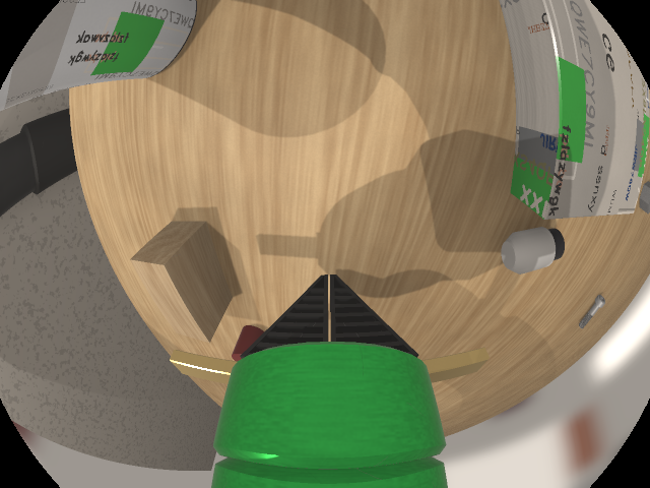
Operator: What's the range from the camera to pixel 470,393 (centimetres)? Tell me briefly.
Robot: About 24 cm from the camera.
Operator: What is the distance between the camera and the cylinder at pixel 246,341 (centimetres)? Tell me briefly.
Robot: Looks like 15 cm.
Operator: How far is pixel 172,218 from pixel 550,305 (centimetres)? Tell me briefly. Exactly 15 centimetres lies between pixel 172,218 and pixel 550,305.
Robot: 15 cm, as you mentioned.
